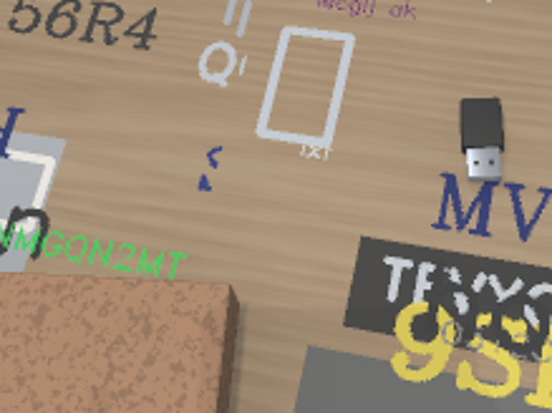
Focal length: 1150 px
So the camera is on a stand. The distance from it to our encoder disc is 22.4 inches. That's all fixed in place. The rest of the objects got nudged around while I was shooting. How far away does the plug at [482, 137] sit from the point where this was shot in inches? Looks like 17 inches.
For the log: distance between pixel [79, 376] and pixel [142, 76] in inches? That's roughly 5.3 inches.
